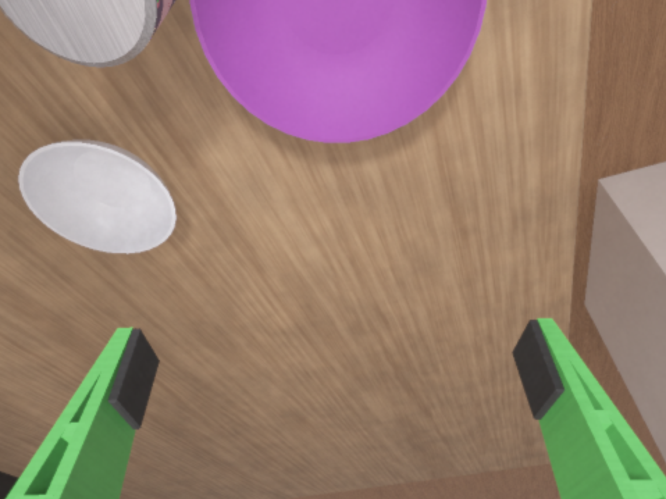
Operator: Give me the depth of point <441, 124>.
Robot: Somewhere near 372 mm.
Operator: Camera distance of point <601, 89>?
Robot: 1004 mm from the camera.
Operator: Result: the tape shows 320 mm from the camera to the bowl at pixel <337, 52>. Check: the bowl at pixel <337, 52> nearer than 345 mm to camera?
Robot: Yep.
